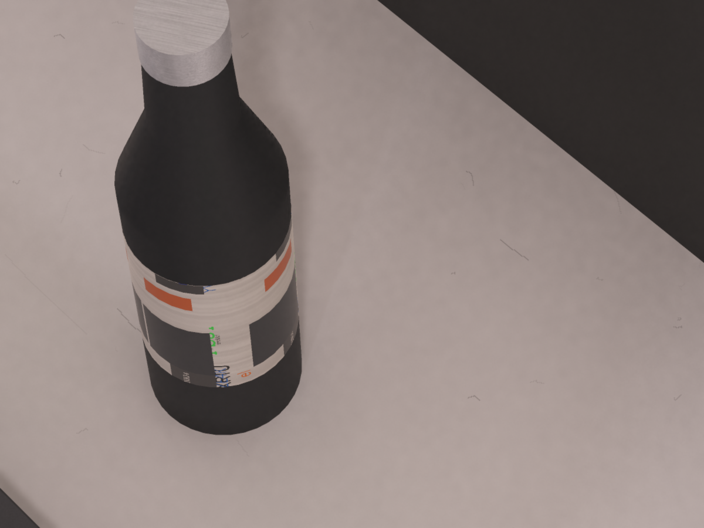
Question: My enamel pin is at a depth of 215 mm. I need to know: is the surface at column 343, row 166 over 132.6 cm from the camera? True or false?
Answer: False

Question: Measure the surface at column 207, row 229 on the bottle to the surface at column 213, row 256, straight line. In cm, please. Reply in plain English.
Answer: The straight-line distance between the surface at column 207, row 229 on the bottle and the surface at column 213, row 256 is 1.3 cm.

